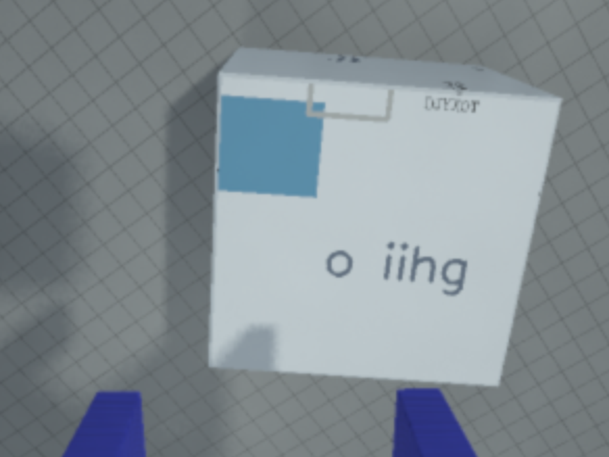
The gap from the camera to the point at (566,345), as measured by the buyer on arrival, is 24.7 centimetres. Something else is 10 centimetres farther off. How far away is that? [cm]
34.7
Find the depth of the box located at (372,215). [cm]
15.9
